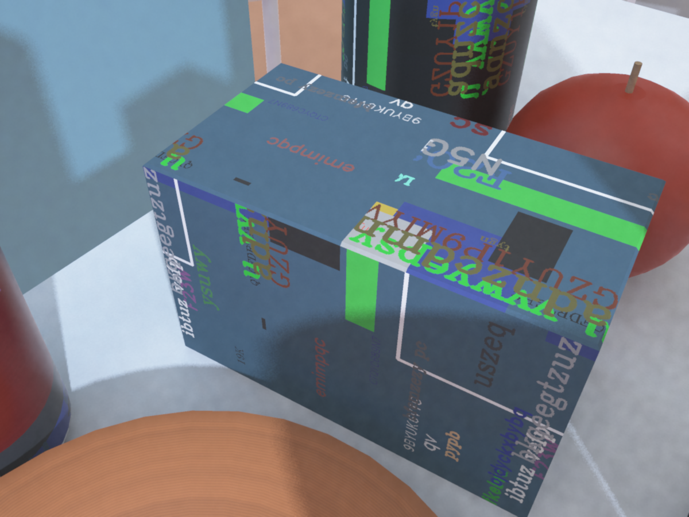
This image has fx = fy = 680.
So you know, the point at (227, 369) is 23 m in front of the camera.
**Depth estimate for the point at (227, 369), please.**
I think there's been a mix-up: it looks like 23 cm, not 23 m.

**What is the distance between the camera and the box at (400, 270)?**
15 cm

